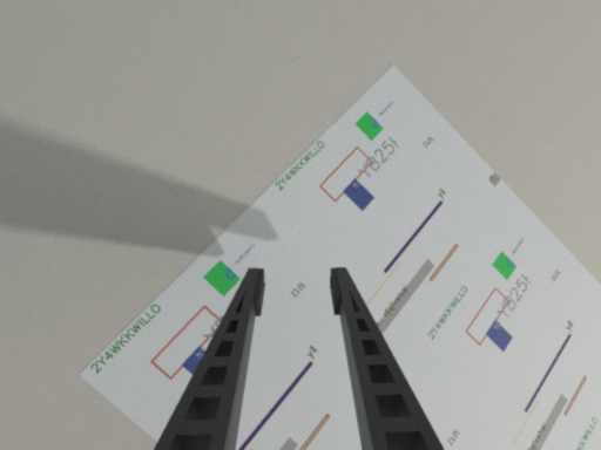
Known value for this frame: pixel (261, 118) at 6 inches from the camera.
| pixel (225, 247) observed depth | 6 inches |
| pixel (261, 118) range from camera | 6 inches |
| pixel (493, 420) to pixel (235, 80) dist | 8 inches |
